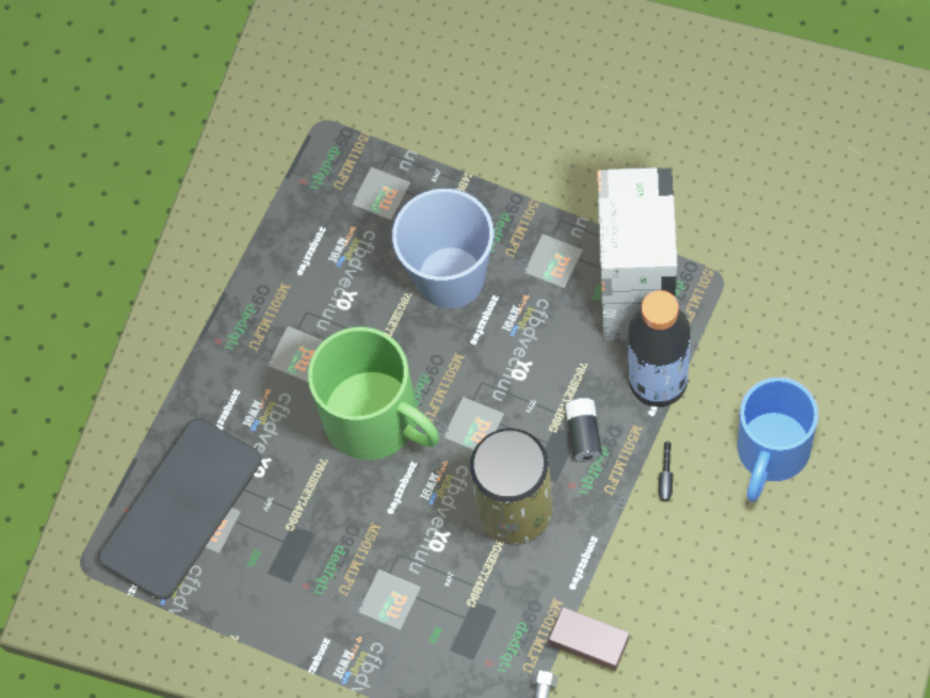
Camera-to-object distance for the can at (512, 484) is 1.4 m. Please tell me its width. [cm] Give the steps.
Distance: about 140.0 cm, as given
Endpoints: (474, 493), (550, 479)
Size in the image = sqrt((550 - 474)^2 + (493 - 479)^2) = 77 px
Focal length: about 2410 px
Real size = distance * size in the image / focal length = 140.0 * 77 / 2410 = 4.5 cm
